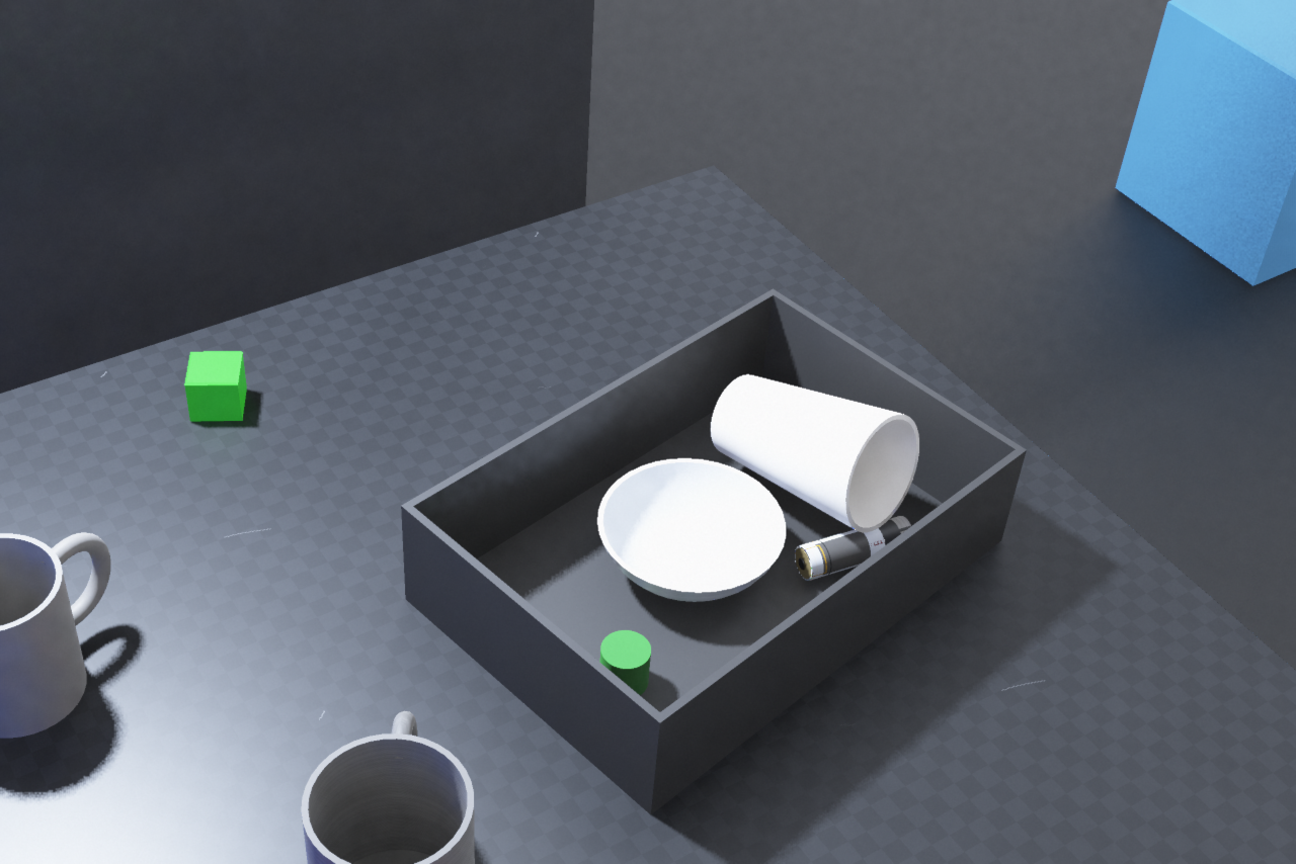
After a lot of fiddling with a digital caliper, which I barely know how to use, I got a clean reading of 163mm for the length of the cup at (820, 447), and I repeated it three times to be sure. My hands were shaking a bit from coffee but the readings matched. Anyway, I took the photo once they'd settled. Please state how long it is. 163mm.
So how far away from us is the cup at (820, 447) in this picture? Approximately 1338mm.
